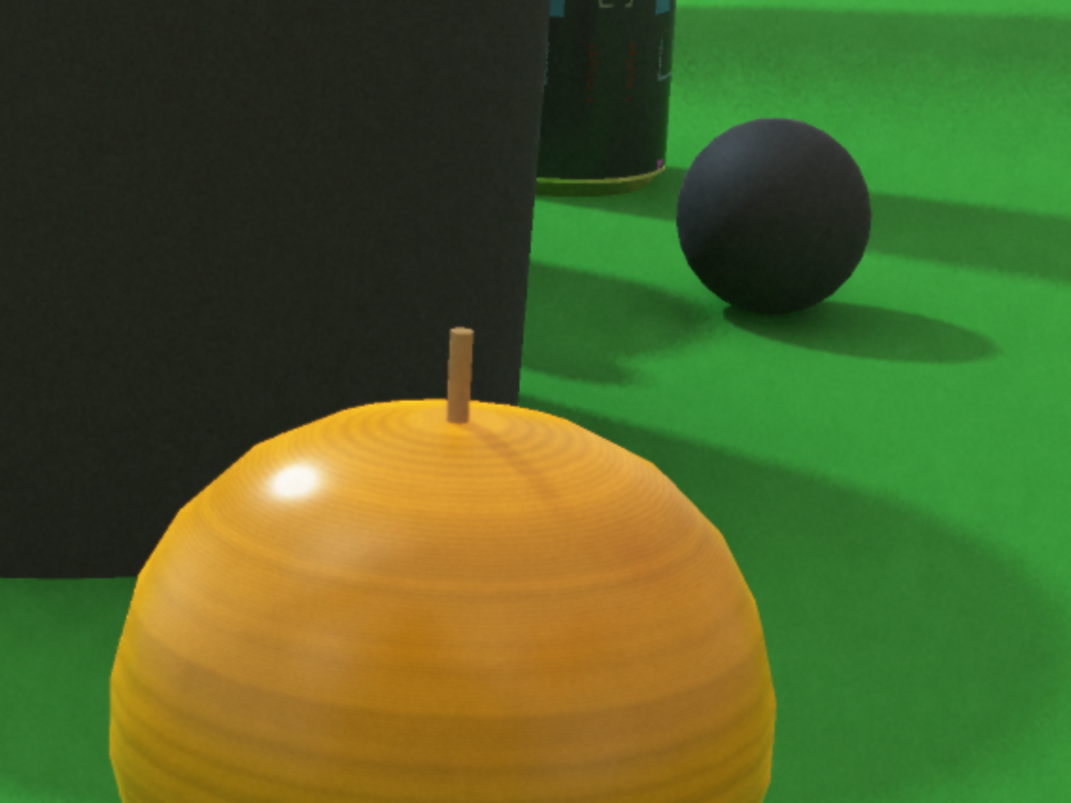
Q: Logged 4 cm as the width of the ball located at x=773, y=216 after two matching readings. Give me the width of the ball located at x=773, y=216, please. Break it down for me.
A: Actual size = 4.0 cm (given)
No estimate is needed, so the answer is 4.0 cm.
